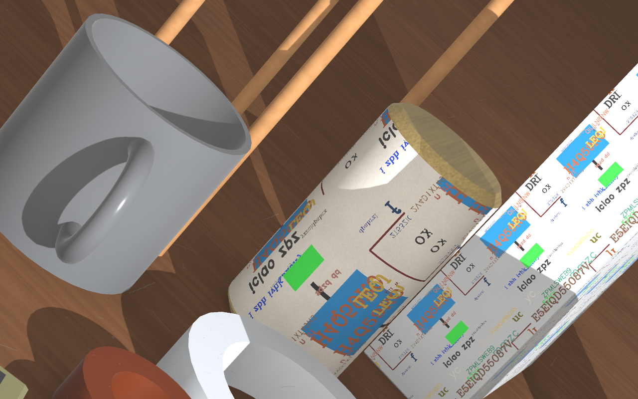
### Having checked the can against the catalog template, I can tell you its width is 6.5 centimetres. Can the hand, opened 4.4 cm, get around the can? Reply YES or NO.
NO.

